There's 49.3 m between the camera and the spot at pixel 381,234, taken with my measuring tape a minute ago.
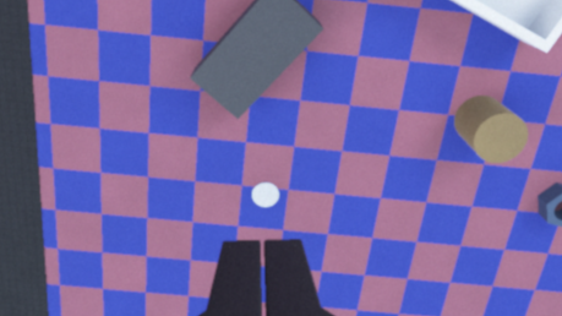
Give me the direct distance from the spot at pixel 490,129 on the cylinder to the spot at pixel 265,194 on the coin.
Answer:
18.8 centimetres
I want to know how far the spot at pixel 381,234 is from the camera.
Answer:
Roughly 49.3 centimetres. The 49.3 m figure must have the wrong number or unit.
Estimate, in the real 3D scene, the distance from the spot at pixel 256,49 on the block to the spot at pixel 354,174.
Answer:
14.6 centimetres
